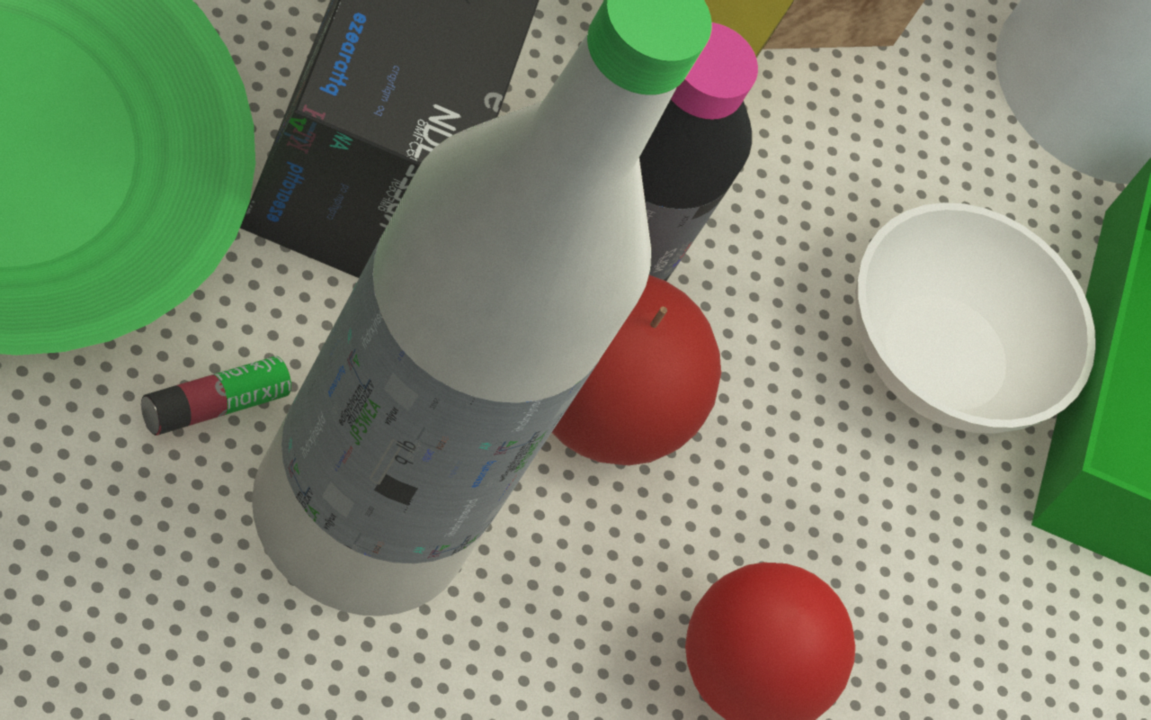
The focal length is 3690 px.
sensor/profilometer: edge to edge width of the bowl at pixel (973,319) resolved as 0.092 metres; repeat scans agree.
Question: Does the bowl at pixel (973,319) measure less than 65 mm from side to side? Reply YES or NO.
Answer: NO

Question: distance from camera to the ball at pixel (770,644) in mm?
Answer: around 1211 mm

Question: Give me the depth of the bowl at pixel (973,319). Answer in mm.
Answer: around 1367 mm

